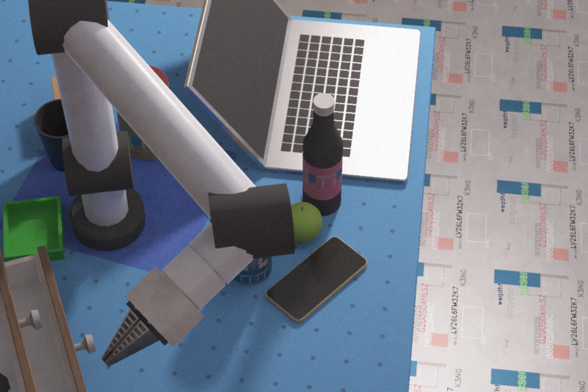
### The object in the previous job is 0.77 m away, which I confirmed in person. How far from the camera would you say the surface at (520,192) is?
3.11 m.

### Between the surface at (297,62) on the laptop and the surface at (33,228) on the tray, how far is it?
0.53 m.

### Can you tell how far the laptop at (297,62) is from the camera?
2.29 m.

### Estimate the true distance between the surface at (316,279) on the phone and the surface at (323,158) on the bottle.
0.18 m.

